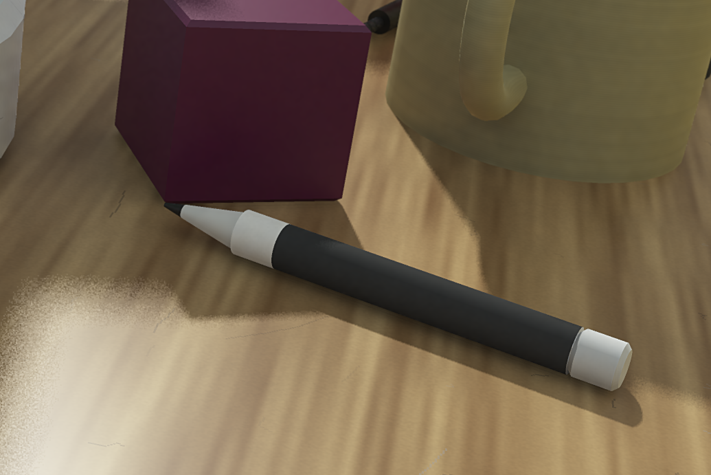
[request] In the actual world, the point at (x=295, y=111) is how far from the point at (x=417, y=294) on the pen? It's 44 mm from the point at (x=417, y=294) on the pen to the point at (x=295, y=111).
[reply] 44 mm
